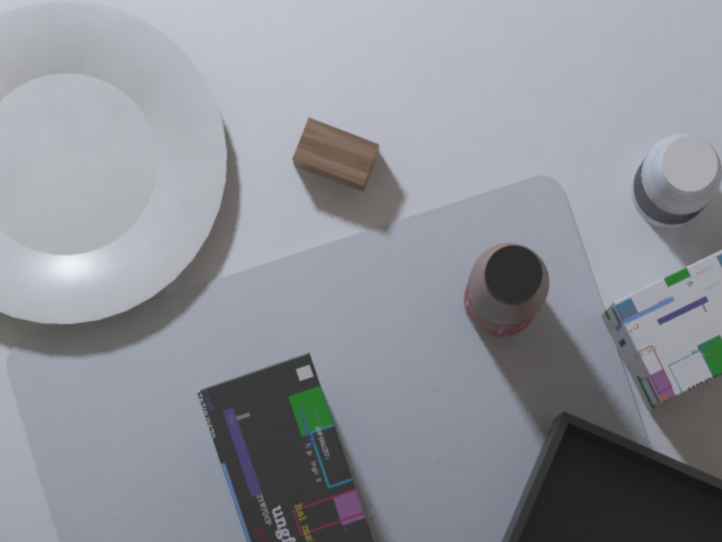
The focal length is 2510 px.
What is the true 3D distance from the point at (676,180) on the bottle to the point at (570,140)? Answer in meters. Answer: Approximately 0.12 meters
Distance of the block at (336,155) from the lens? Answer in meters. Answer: Approximately 1.42 meters
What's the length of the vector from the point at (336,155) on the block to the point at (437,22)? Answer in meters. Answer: Approximately 0.1 meters
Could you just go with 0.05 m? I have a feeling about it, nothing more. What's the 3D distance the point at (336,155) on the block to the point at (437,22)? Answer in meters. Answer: Approximately 0.1 meters
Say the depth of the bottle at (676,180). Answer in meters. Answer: Approximately 1.35 meters
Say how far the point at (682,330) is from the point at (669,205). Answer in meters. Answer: Approximately 0.07 meters
